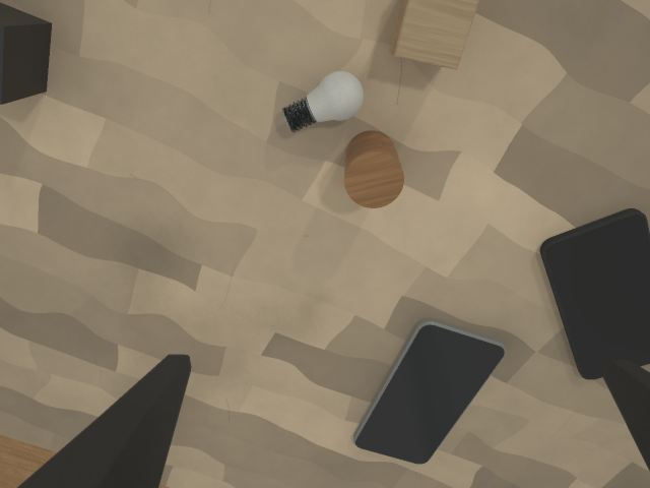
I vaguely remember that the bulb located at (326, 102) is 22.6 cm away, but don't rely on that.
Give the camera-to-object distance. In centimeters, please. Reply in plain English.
In camera coordinates, the bulb located at (326, 102) has a depth of 25.4 cm.
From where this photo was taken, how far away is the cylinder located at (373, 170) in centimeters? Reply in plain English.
The camera is separated from the cylinder located at (373, 170) by 25 cm.
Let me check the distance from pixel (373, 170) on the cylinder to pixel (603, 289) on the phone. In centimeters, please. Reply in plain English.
A string stretched from pixel (373, 170) on the cylinder to pixel (603, 289) on the phone would measure 20.4 cm.
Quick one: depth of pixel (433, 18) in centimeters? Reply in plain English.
The scene depth at pixel (433, 18) is 22.4 cm.
